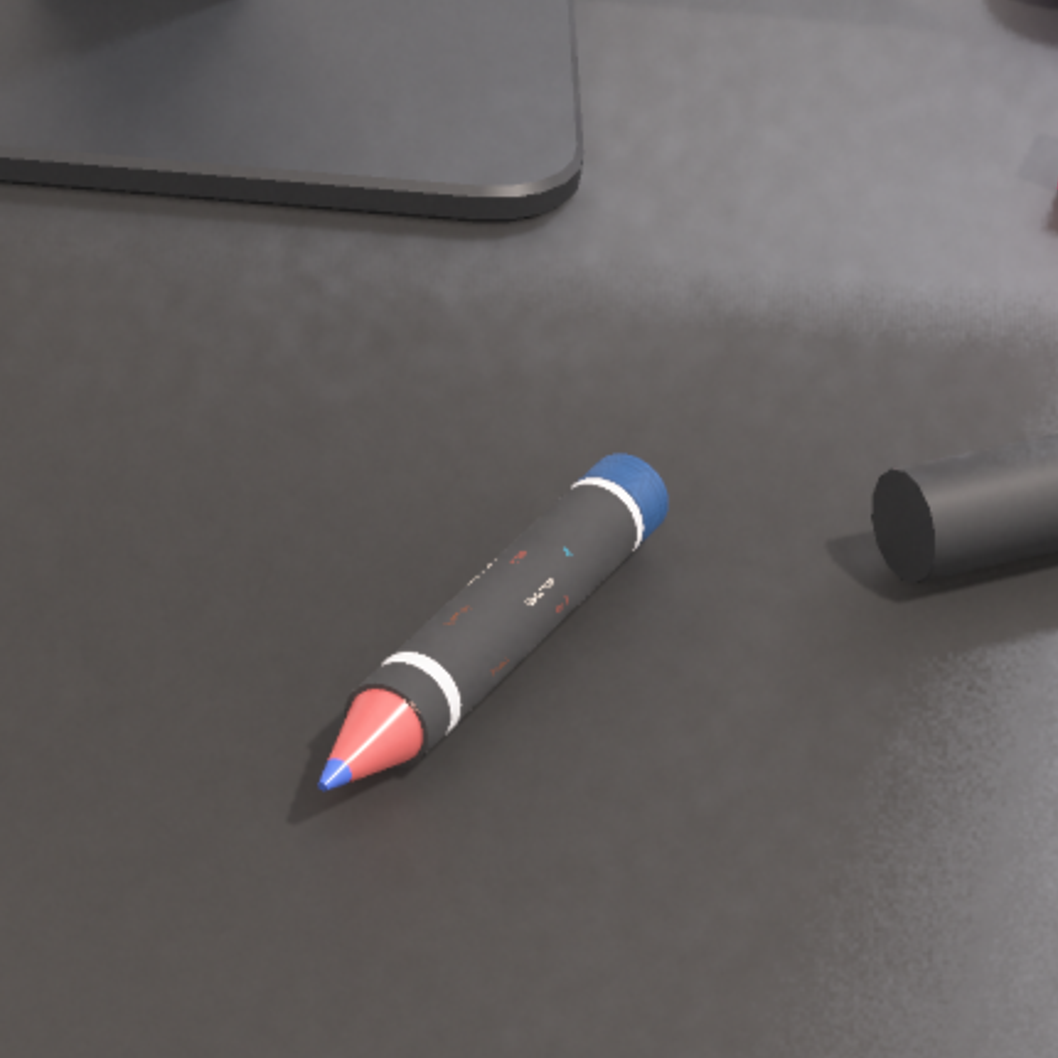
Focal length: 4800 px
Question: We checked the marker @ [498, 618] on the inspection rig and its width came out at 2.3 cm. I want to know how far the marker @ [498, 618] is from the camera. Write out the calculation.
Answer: True size = 2.3 cm (given)
Edges: (455, 596), (518, 662)
Size in pixels = sqrt((518 - 455)**2 + (662 - 596)**2) = 91 px
Distance = focal length * true size / size in pixels = 4800 * 2.3 / 91 = 121.3 cm
